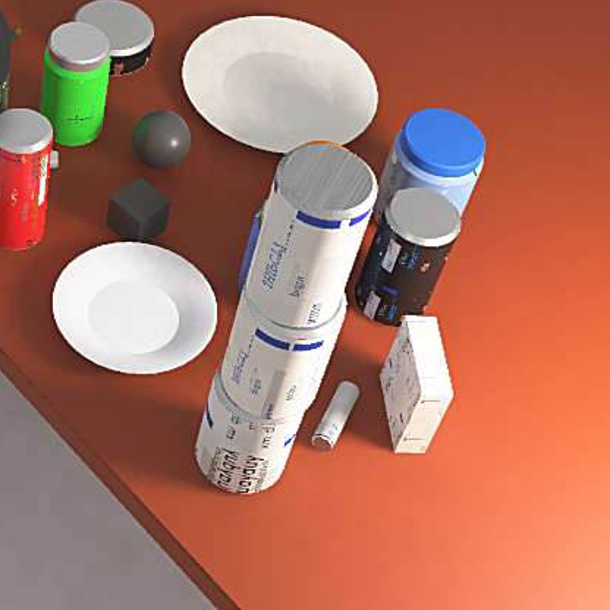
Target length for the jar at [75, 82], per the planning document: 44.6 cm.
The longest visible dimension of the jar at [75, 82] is 11.9 cm.
